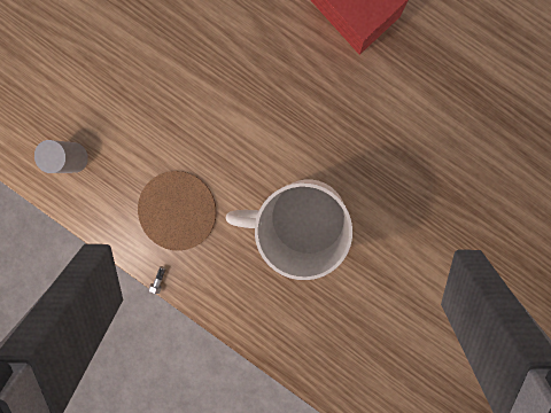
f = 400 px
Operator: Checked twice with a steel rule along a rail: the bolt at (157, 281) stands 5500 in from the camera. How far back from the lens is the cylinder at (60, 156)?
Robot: 17 in
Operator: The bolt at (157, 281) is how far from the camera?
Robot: 5500 in can't be right. It looks like about 19 in.
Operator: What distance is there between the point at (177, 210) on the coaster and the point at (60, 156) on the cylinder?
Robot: 5 in
